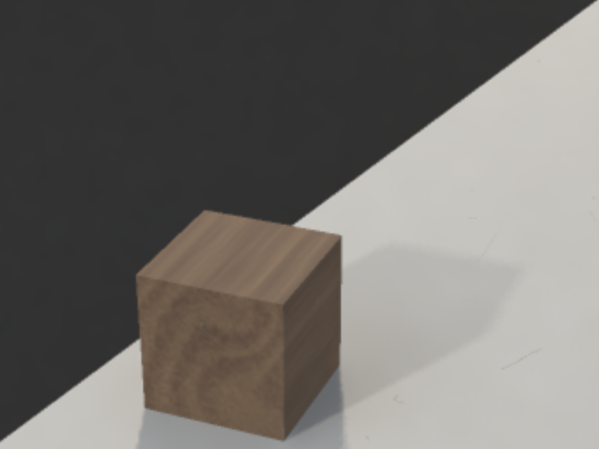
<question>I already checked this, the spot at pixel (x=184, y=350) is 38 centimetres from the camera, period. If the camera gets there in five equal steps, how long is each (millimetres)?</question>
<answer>76 mm.</answer>
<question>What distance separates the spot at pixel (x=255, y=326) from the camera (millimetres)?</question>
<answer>About 368 mm.</answer>
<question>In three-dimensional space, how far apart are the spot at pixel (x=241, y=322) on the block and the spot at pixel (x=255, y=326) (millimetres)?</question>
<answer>About 4 mm.</answer>
